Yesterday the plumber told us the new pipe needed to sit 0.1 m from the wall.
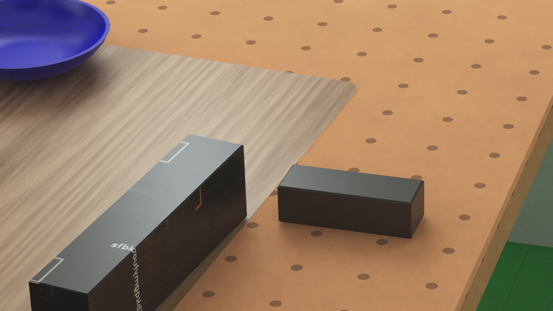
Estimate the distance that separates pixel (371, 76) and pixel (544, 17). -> Roughly 0.15 m
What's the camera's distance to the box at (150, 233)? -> Roughly 1.27 m
